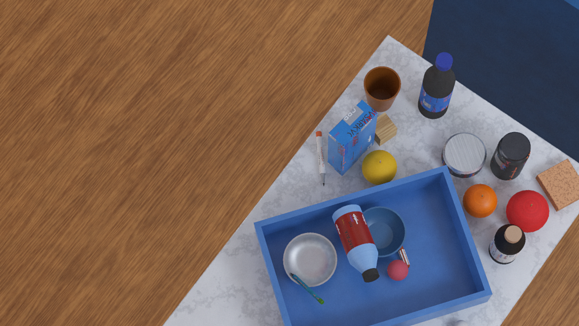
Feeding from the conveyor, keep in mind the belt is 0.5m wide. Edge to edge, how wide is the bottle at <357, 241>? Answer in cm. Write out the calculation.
Depth ≈ 223.8 cm
Edges: (344, 249), (372, 238)
Apparent size = √((372 − 344)² + (249 − 238)²) = 30 px
Focal length ≈ 1220 px
True size = depth × apparent size / focal length = 223.8 × 30 / 1220 = 5.5 cm
